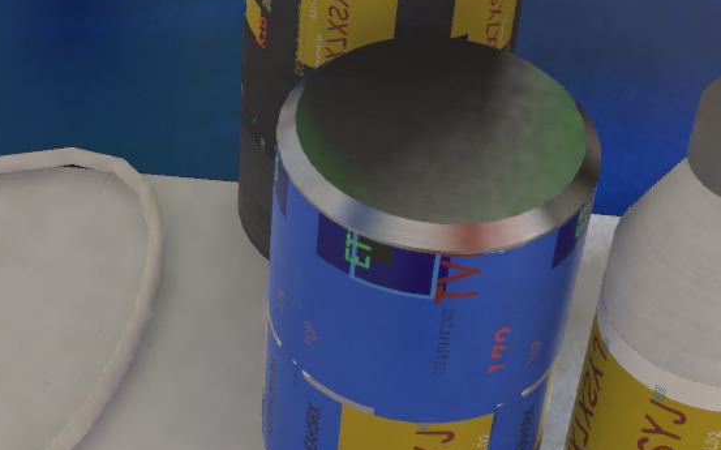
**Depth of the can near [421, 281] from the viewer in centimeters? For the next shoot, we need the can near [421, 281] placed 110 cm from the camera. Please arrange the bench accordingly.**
Approximately 39.2 cm.

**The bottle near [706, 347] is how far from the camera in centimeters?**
Approximately 38.9 cm.

